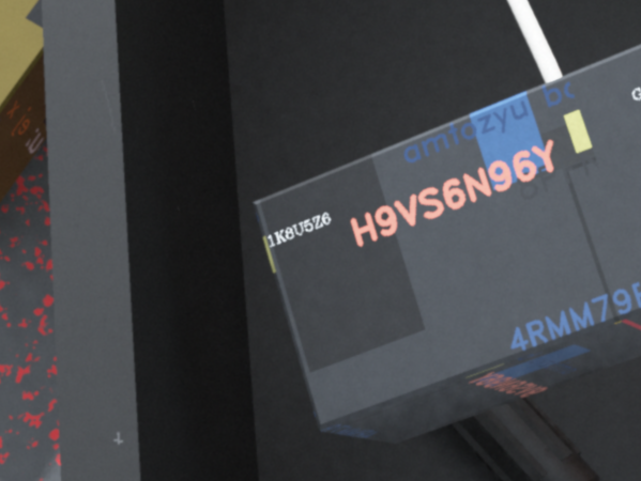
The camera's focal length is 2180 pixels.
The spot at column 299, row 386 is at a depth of 51.2 centimeters.
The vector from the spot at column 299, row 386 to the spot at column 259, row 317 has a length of 1.9 centimeters.
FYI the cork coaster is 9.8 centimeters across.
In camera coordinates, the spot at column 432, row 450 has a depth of 50.4 centimeters.
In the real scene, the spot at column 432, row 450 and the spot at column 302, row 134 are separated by 8.5 centimeters, point to point.
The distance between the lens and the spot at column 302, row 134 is 53.2 centimeters.
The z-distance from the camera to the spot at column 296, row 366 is 51.3 centimeters.
